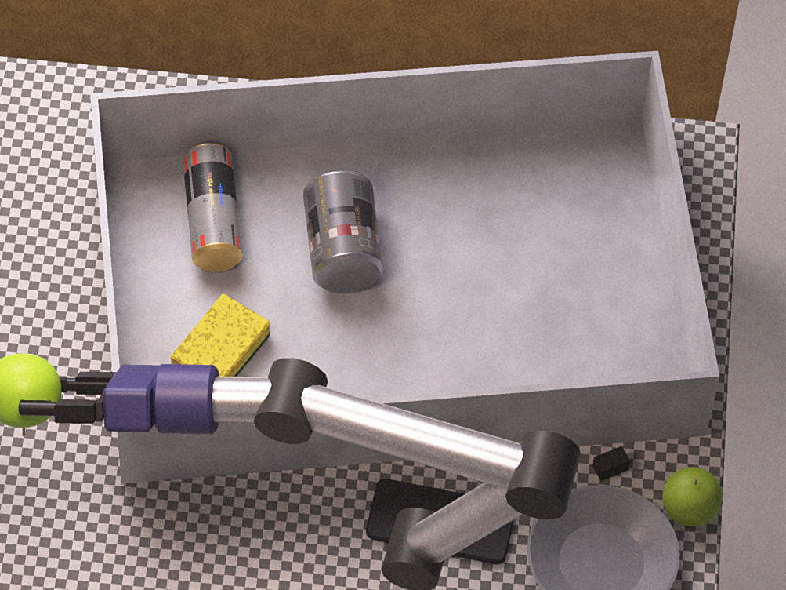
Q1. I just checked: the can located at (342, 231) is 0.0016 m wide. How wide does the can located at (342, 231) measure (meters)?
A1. That 0.0016 m doesn't fit this picture. I'd estimate 0.07 m.

